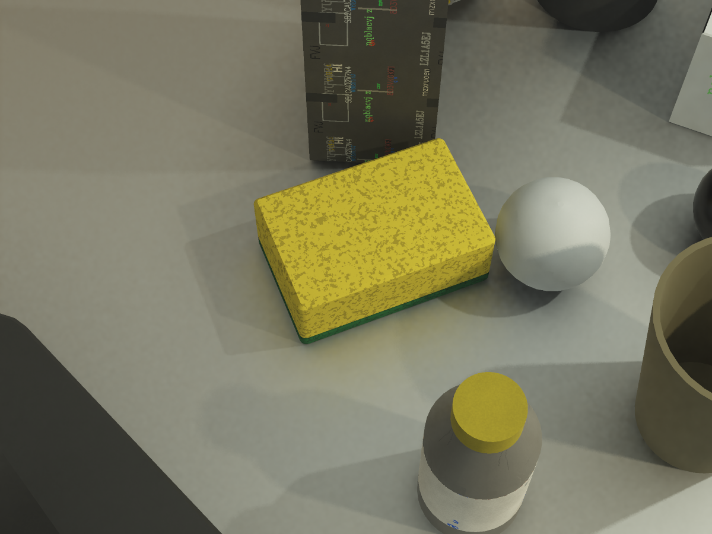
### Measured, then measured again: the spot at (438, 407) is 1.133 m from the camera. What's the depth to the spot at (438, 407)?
1.133 m.

